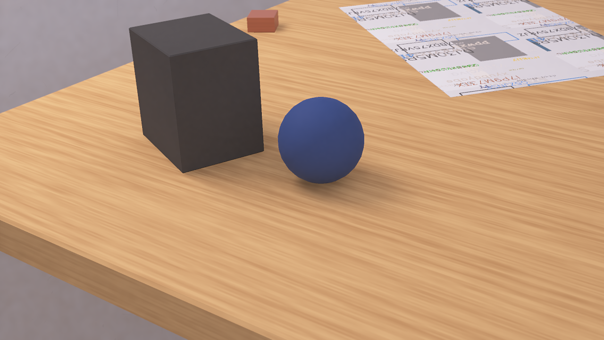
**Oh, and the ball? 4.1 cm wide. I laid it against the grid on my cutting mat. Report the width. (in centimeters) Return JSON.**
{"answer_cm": 4.1}

